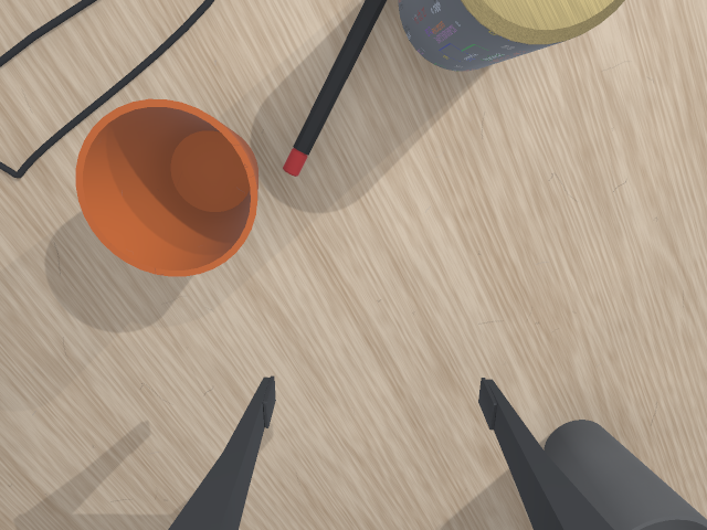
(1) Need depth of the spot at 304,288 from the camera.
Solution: 0.3 metres
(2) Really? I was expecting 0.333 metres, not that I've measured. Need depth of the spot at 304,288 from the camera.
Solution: 0.3 metres
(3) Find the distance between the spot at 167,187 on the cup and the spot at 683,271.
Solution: 0.337 metres
